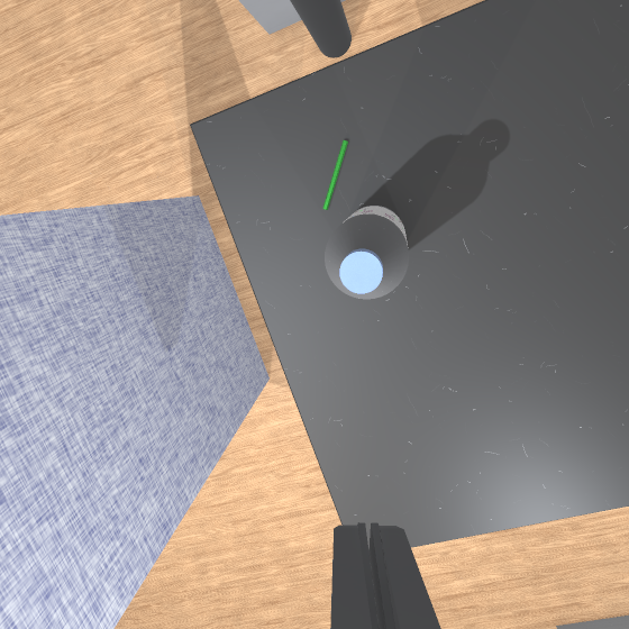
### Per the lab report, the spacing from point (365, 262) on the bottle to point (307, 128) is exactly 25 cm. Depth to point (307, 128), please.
54.1 cm

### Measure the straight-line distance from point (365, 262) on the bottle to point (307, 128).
25 cm

